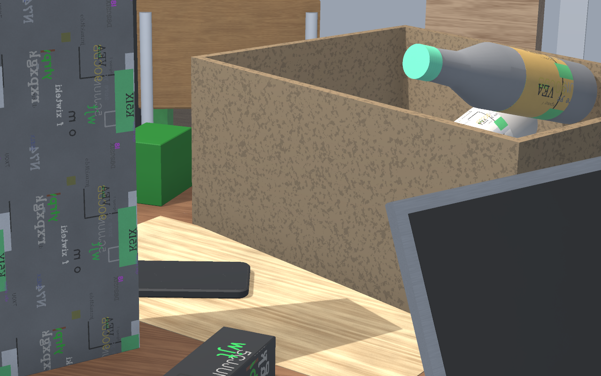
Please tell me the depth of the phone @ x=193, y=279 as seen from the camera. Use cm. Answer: The depth is 109.8 centimeters.
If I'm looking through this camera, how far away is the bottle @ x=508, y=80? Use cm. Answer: Looks like 111 centimeters.
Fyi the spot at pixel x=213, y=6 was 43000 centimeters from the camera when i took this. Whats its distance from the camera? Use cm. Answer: It looks closer to 287.7 centimeters, so I'd double-check that 43000 centimeters.
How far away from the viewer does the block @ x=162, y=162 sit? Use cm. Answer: Depth: 130.7 centimeters.
